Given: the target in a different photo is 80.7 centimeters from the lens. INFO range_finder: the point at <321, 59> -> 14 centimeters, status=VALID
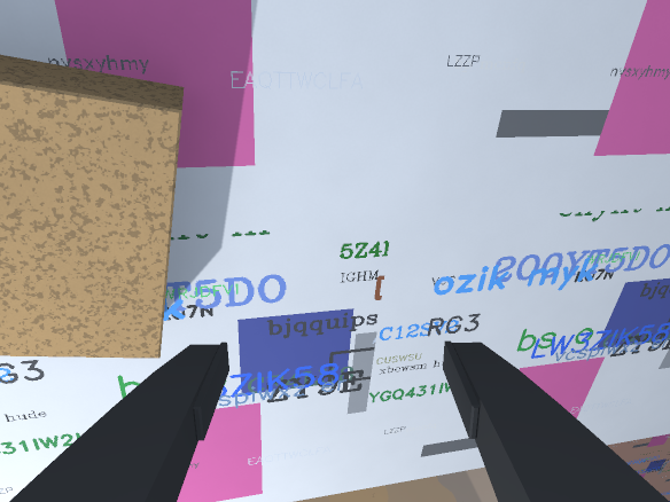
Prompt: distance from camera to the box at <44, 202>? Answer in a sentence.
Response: The box at <44, 202> is at a depth of 12.1 centimeters.

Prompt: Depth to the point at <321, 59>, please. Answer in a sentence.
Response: The point at <321, 59> is at a depth of 14 centimeters.

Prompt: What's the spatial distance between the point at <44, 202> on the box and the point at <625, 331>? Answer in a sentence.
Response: A straight line from the point at <44, 202> on the box to the point at <625, 331> would be 24 centimeters long.

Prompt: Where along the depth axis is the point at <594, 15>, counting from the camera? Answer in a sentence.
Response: The point at <594, 15> has a depth from the camera of 15.1 centimeters.

